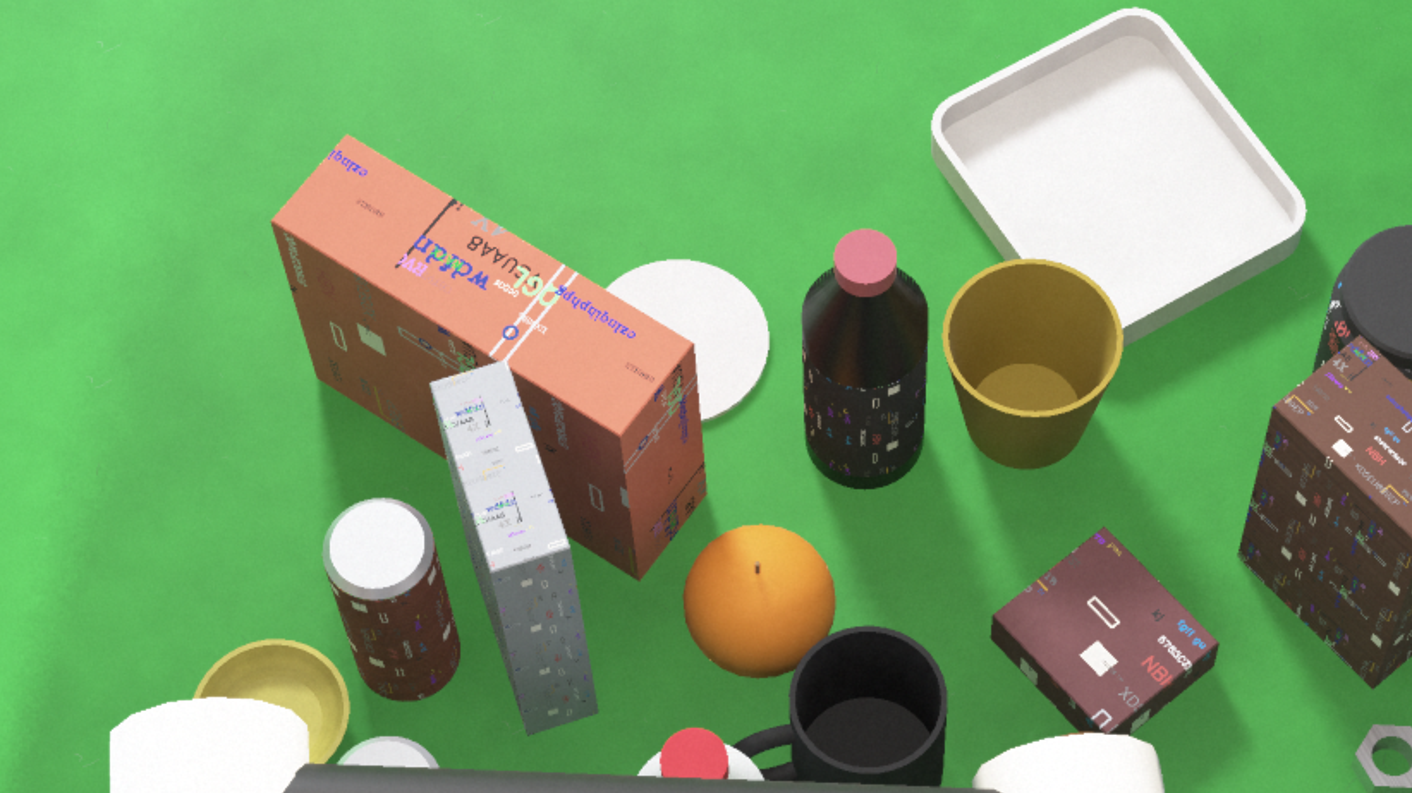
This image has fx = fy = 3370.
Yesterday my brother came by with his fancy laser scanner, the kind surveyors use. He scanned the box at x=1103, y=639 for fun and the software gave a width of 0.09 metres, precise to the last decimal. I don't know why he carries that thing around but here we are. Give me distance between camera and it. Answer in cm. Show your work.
Actual size = 9.0 cm (as stated)
Endpoints: (1043, 575), (1165, 705)
Apparent size = √((1165 − 1043)² + (705 − 575)²) = 178 px
Depth = focal length × actual size ÷ apparent size = 3370 × 9.0 ÷ 178 = 170.4 cm
